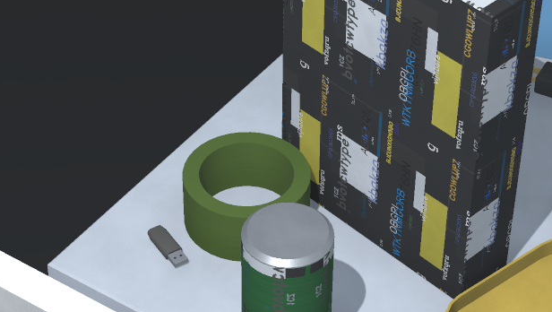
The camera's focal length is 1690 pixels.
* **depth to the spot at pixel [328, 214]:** 138.3 centimetres
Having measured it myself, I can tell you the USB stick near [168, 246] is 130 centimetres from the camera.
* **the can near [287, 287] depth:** 114.6 centimetres
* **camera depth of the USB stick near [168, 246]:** 130 centimetres
